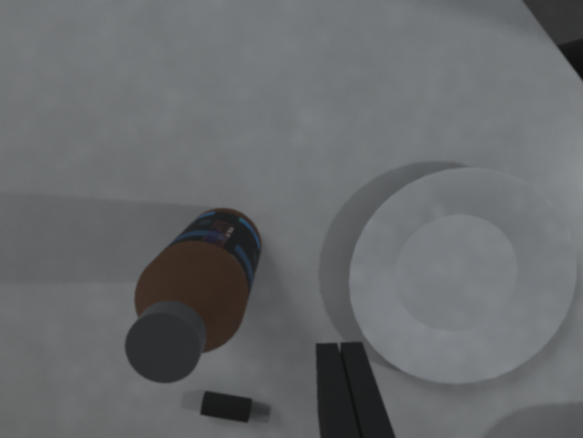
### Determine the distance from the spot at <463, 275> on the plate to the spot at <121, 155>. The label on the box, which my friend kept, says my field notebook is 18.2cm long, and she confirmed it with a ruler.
Approx. 25.6cm

